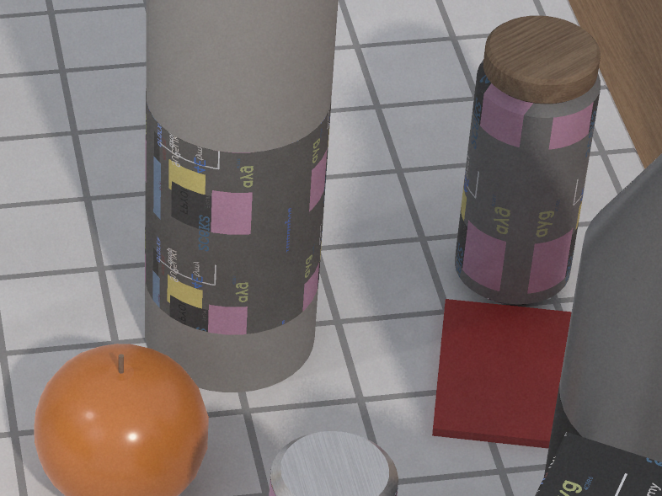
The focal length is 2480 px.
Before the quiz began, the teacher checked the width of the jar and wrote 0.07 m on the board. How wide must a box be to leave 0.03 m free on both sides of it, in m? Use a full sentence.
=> It works out to 0.13 m.
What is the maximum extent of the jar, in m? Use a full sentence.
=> The overall length of the jar works out to 0.18 m.
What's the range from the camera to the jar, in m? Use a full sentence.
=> The distance from the camera to the jar is 1.43 m.
